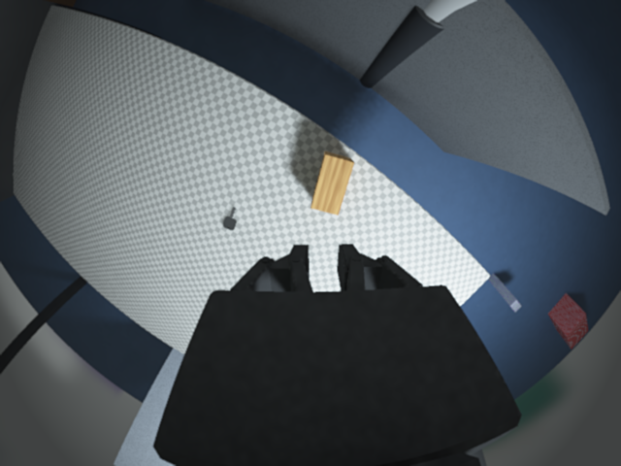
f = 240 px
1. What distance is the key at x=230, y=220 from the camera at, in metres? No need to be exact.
Its depth is about 0.44 meters.
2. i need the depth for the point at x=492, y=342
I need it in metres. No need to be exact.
1.55 meters, roughly.
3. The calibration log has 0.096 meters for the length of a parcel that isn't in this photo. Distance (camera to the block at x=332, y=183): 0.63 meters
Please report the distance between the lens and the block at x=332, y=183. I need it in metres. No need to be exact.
It's 0.63 meters, as stated.
